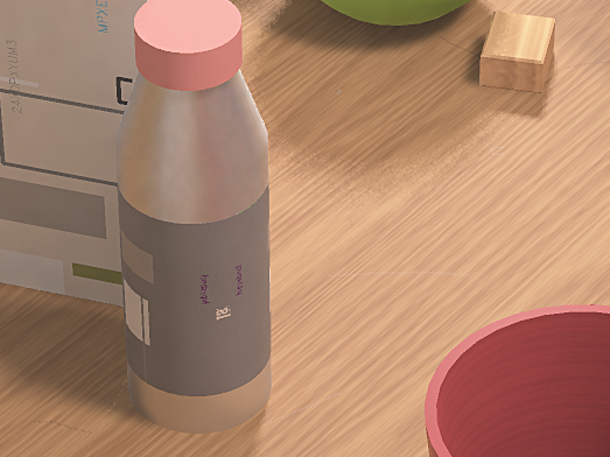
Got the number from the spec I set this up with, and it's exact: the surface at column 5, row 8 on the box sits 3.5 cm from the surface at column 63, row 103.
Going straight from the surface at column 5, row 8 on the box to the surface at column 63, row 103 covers 3.5 cm.
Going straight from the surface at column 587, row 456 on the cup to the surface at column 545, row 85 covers 26.1 cm.
